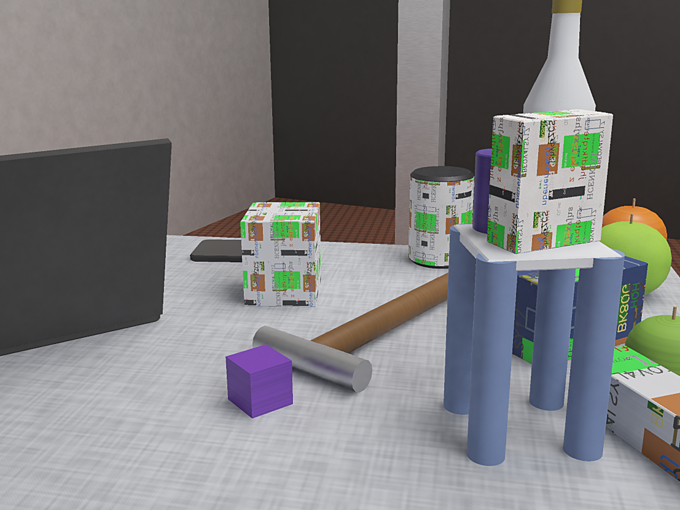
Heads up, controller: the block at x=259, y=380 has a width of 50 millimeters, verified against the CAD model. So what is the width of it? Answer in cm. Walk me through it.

Actual size ≈ 5.0 cm, as given
No estimate is needed, so the answer is 5.0 cm.
